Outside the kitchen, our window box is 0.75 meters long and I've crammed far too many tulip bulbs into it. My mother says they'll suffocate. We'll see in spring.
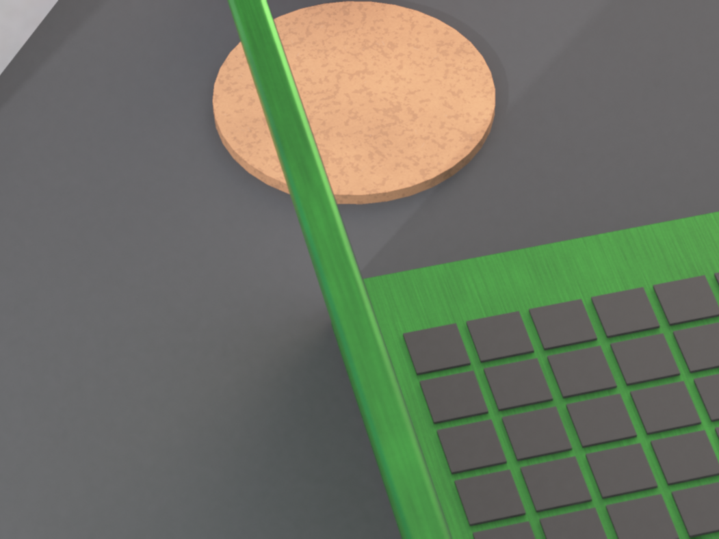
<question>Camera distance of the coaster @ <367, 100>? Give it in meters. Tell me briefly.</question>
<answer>Somewhere near 0.955 meters.</answer>
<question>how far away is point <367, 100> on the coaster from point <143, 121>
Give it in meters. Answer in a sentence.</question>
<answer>My estimate is 0.071 meters.</answer>
